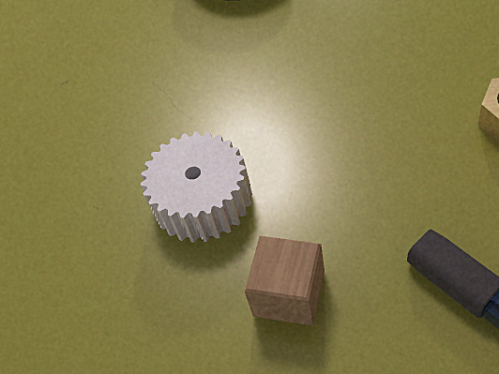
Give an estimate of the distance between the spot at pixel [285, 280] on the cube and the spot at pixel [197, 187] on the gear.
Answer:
5.6 centimetres.
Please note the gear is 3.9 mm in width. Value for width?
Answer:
It looks closer to 3.9 centimetres, so I'd double-check that 3.9 mm.
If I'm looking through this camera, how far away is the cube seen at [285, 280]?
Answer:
24.7 centimetres.
